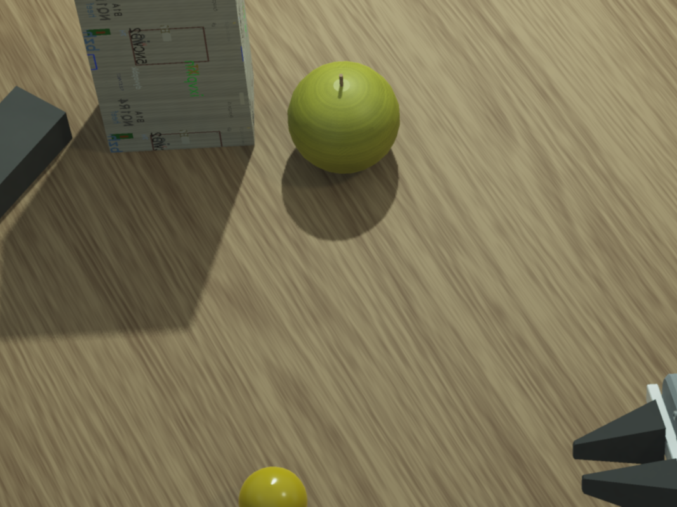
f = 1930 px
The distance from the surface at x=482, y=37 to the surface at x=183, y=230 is 25 centimeters.
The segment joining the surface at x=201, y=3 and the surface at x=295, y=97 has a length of 10 centimeters.
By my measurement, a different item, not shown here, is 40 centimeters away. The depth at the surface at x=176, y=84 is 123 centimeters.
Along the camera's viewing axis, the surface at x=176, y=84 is 123 centimeters out.
